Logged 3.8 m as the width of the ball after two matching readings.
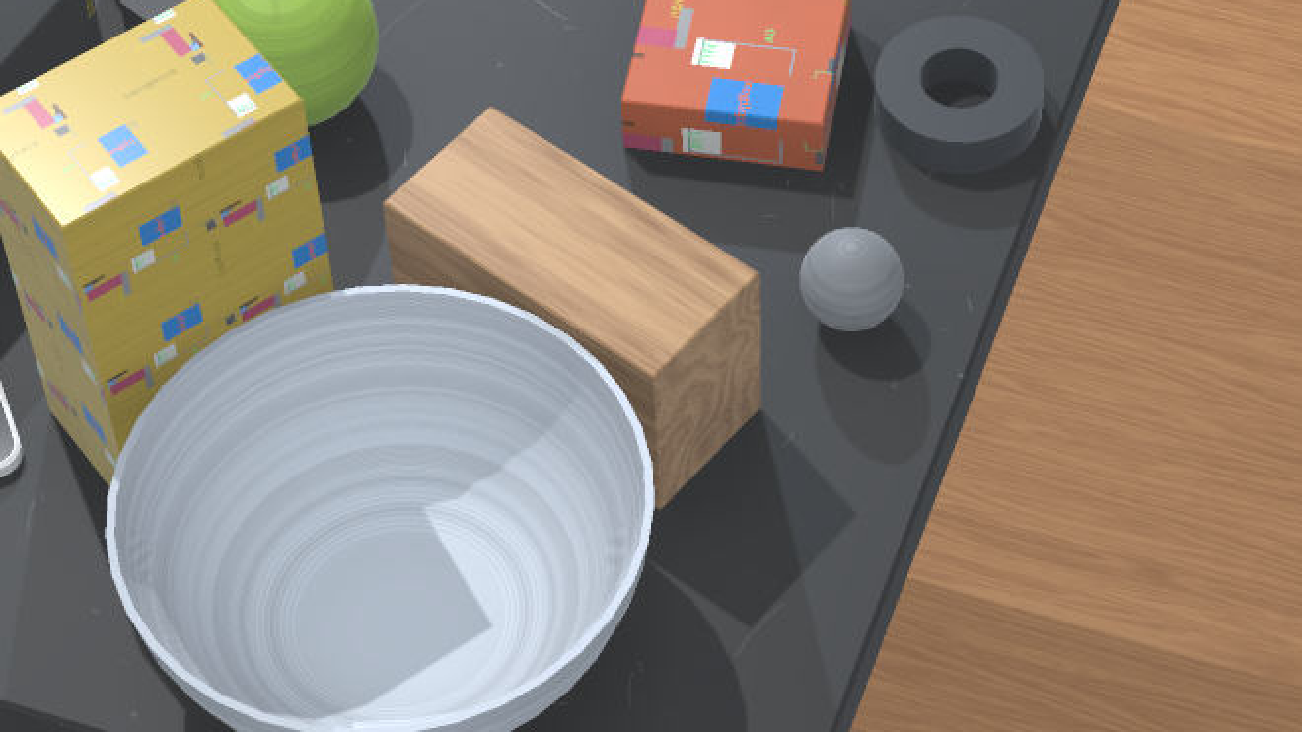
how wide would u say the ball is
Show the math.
3.8 m can't be right, so I'll go by the picture.
Distance ≈ 133.4 cm
Edge pixels: (801, 279), (902, 279)
Size in pixels = 902 - 801 = 101 px
Focal length ≈ 3510 px
Actual size = distance × size in pixels / focal length = 133.4 × 101 / 3510 = 3.8 cm
